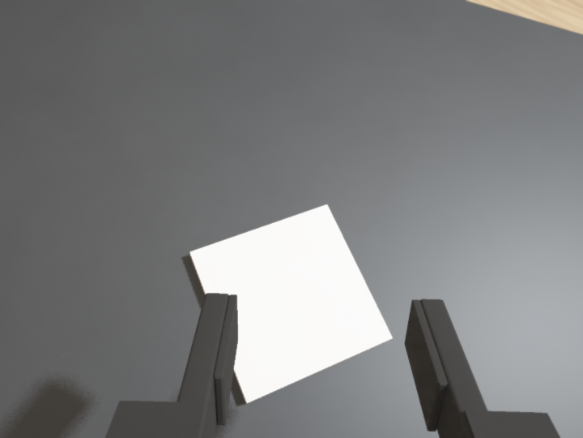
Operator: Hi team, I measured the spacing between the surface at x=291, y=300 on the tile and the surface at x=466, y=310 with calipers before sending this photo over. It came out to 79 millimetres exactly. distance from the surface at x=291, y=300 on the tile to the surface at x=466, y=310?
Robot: 79 millimetres
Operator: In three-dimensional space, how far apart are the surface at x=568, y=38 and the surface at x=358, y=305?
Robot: 218 millimetres
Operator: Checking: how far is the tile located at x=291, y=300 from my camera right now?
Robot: 212 millimetres
